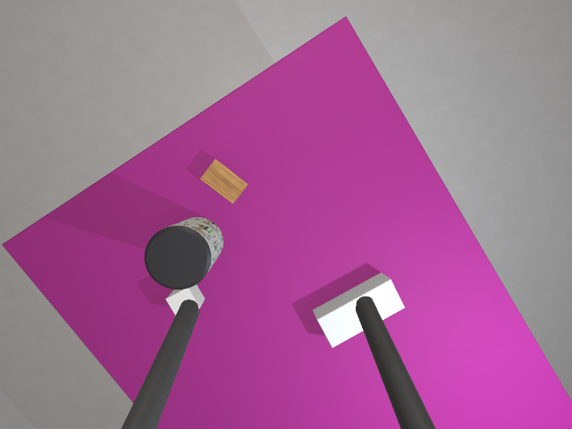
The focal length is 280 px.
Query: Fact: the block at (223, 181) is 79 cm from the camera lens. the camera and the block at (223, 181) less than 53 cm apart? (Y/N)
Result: N
